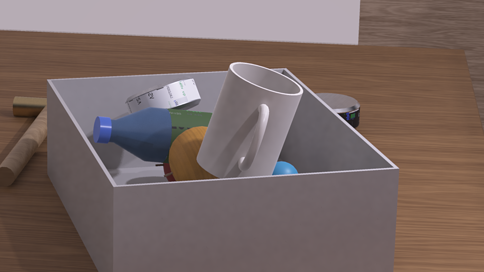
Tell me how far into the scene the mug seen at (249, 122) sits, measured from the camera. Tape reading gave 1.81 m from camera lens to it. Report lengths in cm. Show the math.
Depth = 181.0 cm (as stated)
There's nothing to calculate: the depth is 181.0 cm.
